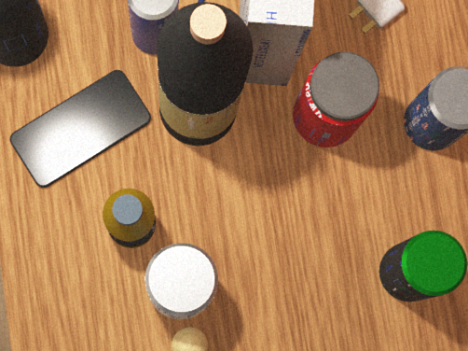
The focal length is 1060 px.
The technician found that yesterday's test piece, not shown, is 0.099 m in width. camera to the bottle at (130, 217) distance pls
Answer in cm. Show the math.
Real size ≈ 5.4 cm
Endpoints: (103, 218), (155, 218)
Apparent size = 155 - 103 = 52 px
Distance from the camera = focal length × real size / apparent size = 1060 × 5.4 / 52 = 110.1 cm
